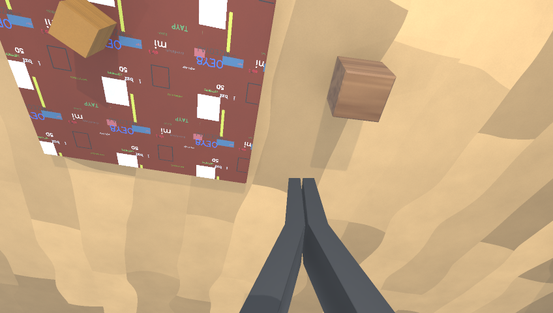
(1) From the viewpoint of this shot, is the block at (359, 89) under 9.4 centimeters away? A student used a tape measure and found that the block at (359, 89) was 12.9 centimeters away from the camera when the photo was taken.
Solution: No
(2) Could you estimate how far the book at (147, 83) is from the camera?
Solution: Around 14.6 centimeters
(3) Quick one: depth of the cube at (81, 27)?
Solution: Around 11.5 centimeters
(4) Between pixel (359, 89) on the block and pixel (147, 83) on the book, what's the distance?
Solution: Around 11.1 centimeters
